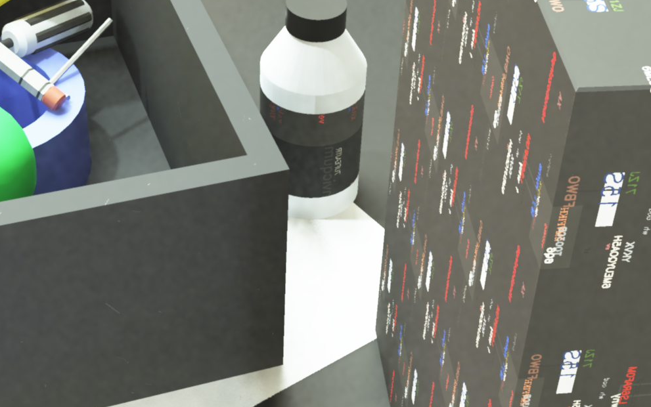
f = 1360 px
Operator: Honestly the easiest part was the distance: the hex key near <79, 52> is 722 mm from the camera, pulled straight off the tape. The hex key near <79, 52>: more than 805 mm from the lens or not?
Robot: Nope
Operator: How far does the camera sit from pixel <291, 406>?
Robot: 625 mm
